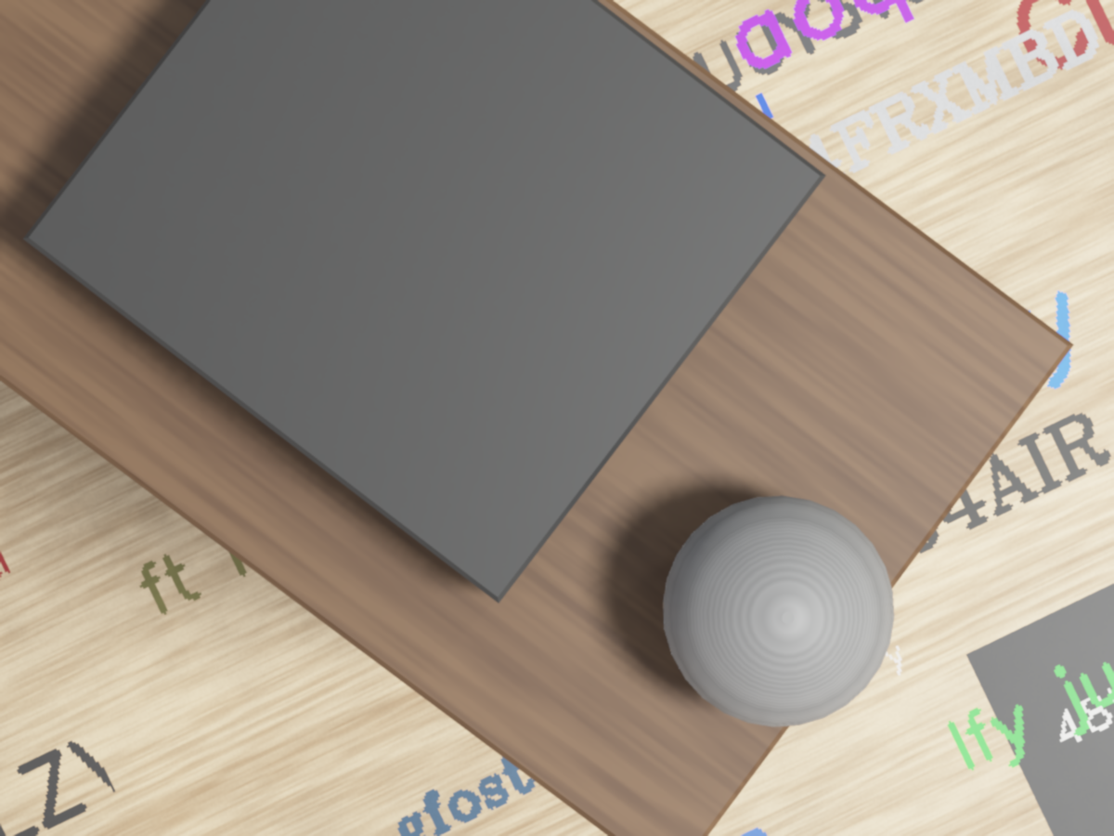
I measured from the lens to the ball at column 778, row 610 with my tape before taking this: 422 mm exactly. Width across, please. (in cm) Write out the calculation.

Depth ≈ 42.2 cm (from the question)
Edges: (664, 592), (891, 630)
Size in pixels = sqrt((891 - 664)^2 + (630 - 592)^2) = 230 px
Focal length ≈ 2760 px
Actual size = depth * size in pixels / focal length = 42.2 * 230 / 2760 = 3.5 cm
